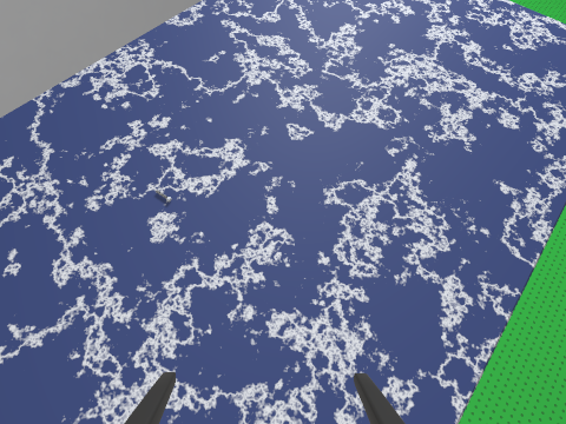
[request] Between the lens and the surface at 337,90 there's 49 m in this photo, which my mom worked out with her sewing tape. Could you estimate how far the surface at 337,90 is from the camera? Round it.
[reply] 49 m can't be right. It looks like about 49 cm.
